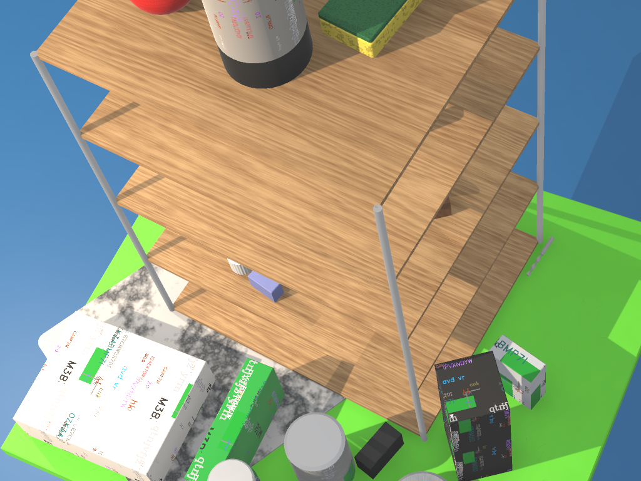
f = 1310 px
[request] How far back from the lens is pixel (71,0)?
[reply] Maybe 316 cm.
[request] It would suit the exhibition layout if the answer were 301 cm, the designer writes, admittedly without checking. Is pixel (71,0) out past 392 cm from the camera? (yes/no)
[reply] No.
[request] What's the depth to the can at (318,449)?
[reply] Approximately 155 cm.
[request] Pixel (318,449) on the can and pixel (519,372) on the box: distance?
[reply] That's roughly 26 cm.
